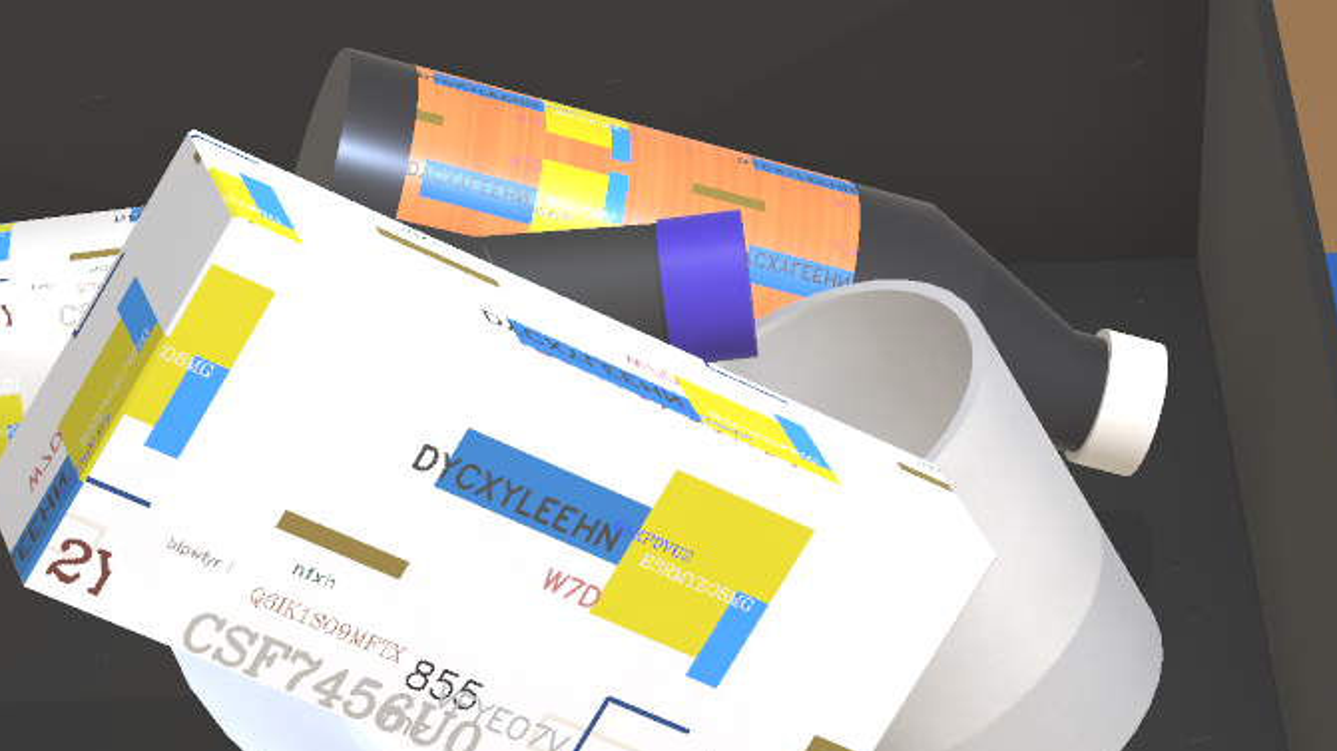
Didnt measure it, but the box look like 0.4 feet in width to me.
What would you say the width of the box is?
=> I'd say 0.3 feet.
